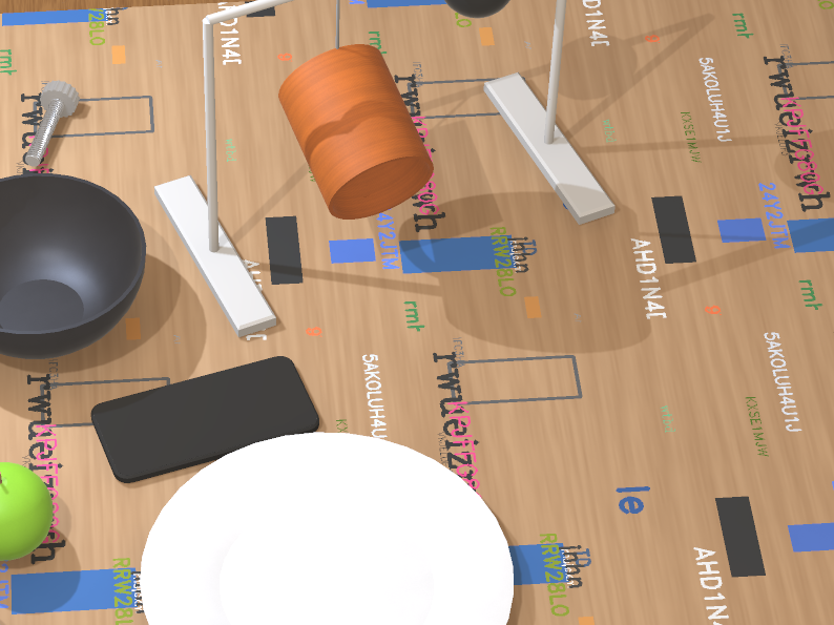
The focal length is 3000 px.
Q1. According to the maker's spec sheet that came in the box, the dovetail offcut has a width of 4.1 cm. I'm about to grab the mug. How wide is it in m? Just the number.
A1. 0.08

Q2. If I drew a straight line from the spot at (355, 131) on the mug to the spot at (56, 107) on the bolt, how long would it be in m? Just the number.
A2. 0.31

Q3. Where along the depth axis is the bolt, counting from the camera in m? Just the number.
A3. 2.31

